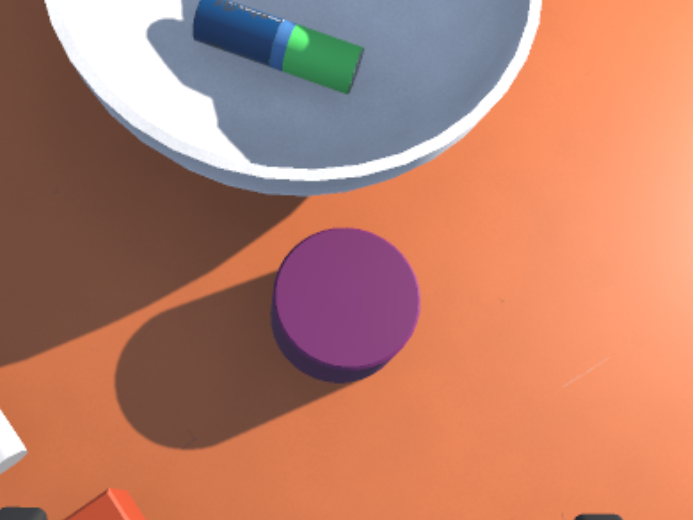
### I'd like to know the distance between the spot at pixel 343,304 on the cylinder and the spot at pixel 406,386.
Roughly 3.4 cm

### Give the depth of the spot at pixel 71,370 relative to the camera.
Roughly 19.1 cm

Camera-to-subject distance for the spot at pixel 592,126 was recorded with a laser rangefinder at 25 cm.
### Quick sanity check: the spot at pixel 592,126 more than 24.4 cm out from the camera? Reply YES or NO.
YES

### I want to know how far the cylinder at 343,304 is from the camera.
Roughly 19.4 cm

